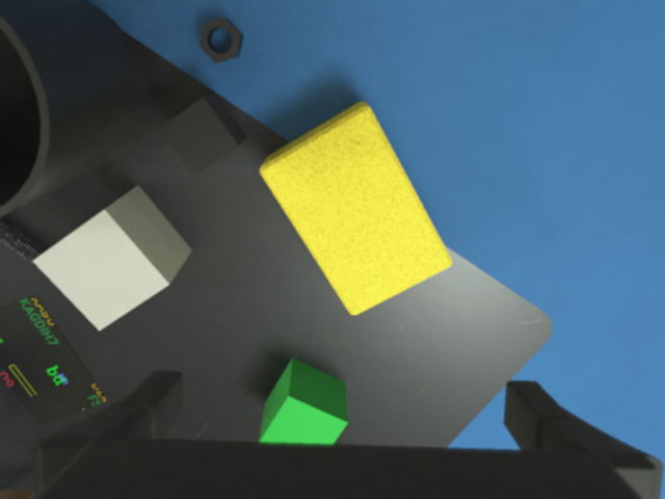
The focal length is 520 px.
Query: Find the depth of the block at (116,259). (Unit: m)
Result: Roughly 0.26 m from the viewpoint.
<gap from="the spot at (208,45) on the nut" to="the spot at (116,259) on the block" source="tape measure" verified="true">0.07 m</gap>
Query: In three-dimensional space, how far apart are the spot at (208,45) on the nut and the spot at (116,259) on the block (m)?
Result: 0.07 m
